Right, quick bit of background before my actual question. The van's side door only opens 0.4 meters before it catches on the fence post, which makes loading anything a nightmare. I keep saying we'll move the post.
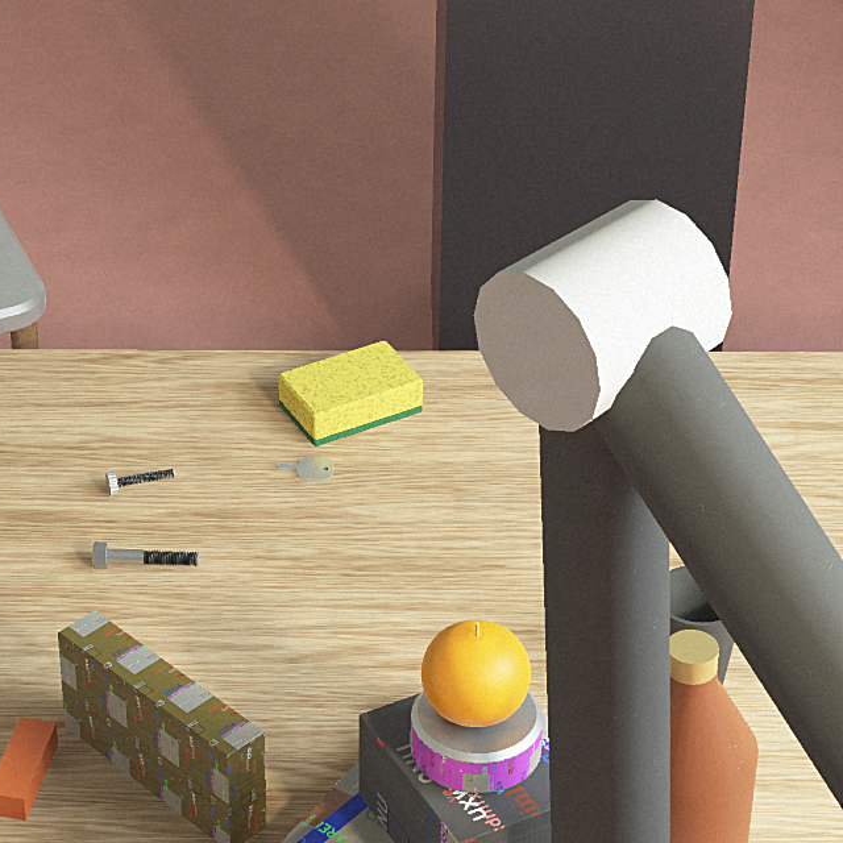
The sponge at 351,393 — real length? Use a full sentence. The span of the sponge at 351,393 along its longest direction is 0.11 meters.
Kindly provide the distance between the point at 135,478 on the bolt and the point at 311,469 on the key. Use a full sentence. The Euclidean distance from the point at 135,478 on the bolt to the point at 311,469 on the key measures 0.14 meters.
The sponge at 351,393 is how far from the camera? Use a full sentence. The camera is separated from the sponge at 351,393 by 2.41 meters.
